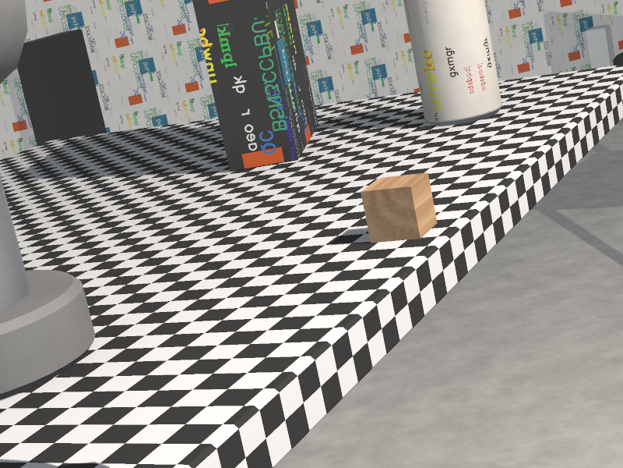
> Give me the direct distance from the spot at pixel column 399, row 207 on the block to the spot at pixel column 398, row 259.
44 mm
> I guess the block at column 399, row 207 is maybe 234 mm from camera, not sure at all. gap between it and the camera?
742 mm
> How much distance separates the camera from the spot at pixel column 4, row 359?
606 mm
